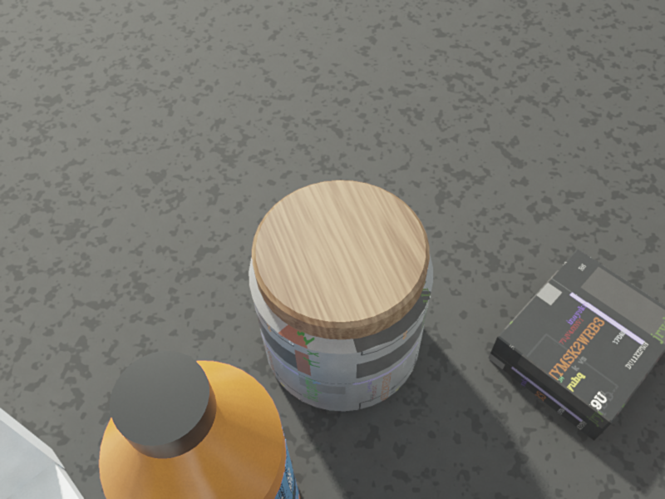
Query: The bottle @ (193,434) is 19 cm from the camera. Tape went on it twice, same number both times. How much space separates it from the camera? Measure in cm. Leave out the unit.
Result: 19
